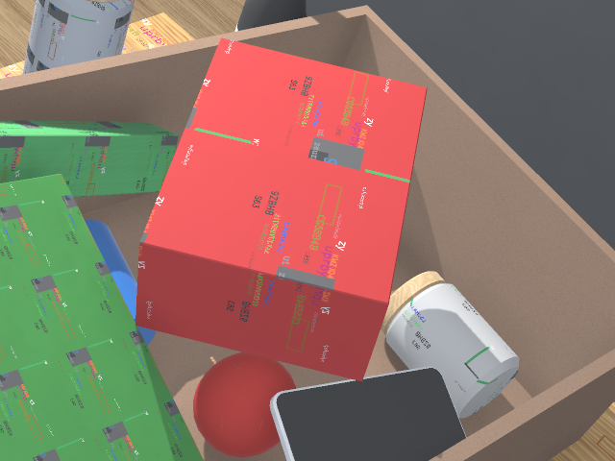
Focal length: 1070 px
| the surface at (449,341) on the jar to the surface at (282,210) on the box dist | 24.2 cm. |
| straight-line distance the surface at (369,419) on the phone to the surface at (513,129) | 55.9 cm. |
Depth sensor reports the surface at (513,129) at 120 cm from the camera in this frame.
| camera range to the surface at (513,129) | 120 cm. |
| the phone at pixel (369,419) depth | 76 cm. |
